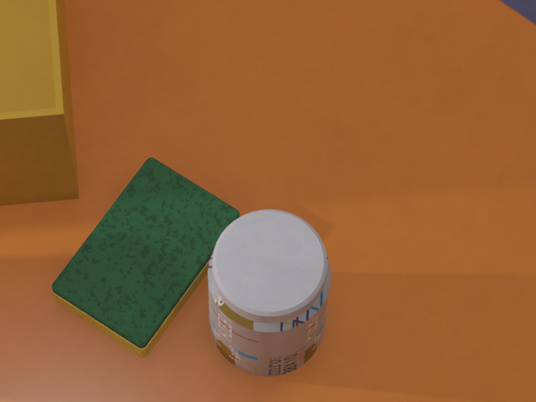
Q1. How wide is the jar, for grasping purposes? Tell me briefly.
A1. Looks like 0.066 m.

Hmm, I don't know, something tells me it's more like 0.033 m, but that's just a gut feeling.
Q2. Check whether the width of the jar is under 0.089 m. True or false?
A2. true

